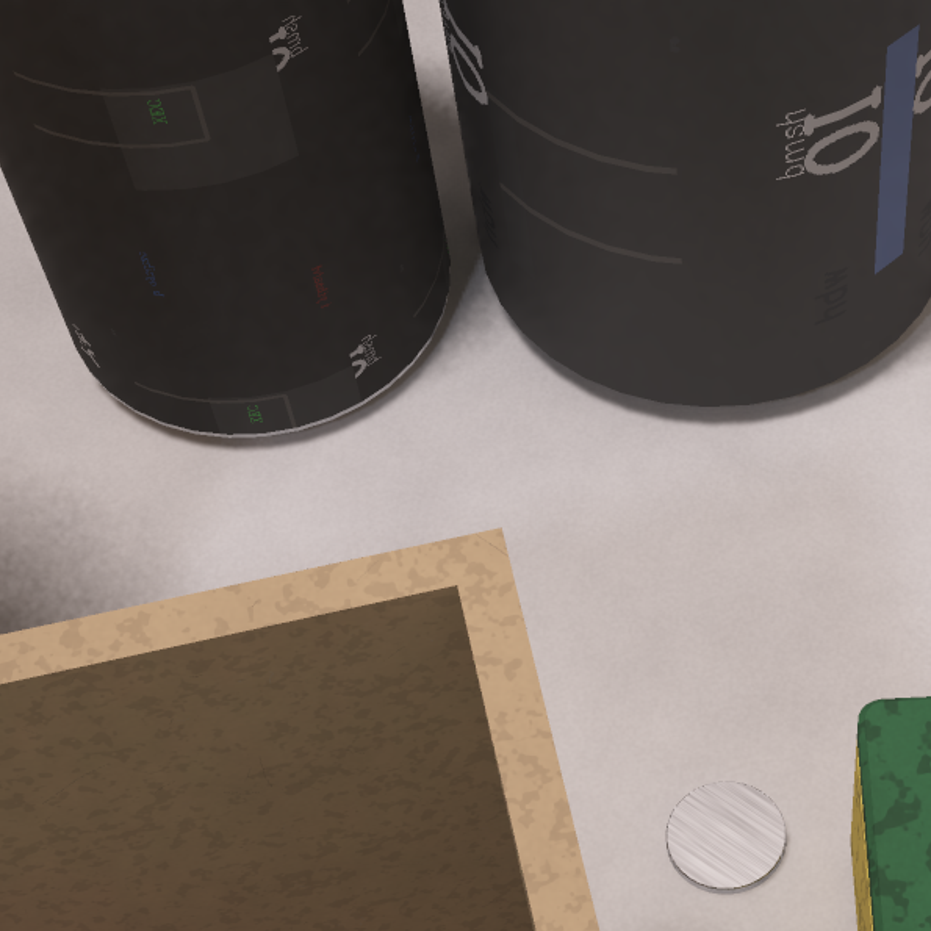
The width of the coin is 1.8 cm.
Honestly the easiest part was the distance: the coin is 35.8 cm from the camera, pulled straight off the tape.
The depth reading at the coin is 35.8 cm.
